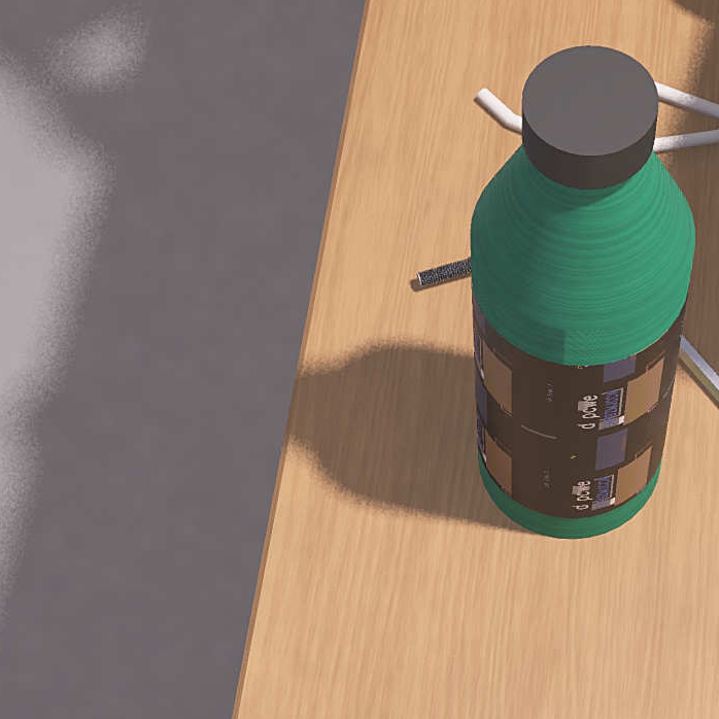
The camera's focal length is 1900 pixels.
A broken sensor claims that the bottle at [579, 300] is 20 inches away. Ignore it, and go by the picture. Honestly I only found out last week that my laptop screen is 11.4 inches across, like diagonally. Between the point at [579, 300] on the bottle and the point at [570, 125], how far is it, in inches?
The 3D distance between the point at [579, 300] on the bottle and the point at [570, 125] comes to 1.9 inches.

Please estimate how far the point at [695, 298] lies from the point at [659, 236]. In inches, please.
Going straight from the point at [695, 298] to the point at [659, 236] covers 6.1 inches.

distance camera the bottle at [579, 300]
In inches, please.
The range from the camera to the bottle at [579, 300] is 17.5 inches.

